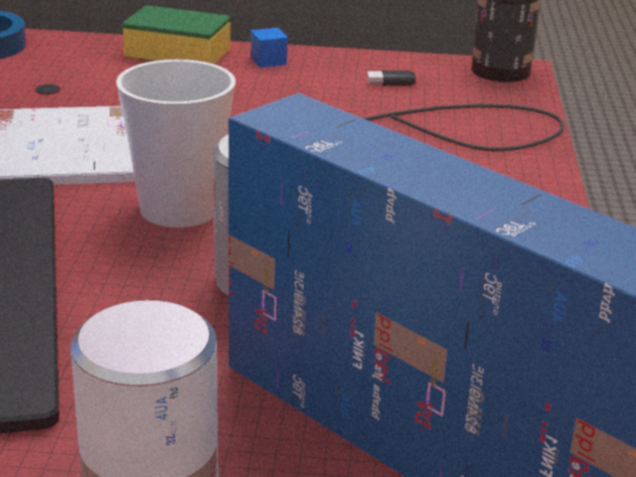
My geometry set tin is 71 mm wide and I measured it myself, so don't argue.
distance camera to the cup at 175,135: 878 mm
